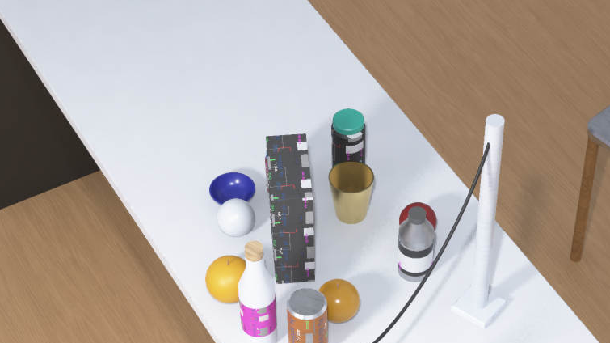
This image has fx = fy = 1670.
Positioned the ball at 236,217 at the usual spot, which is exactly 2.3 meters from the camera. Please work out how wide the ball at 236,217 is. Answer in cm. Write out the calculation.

Distance from the camera = 230.0 cm (your figure)
Edge pixels: (217, 217), (254, 217)
Apparent size = 254 - 217 = 37 px
Physical size = distance from the camera * apparent size / focal length = 230.0 * 37 / 1670 = 5.1 cm
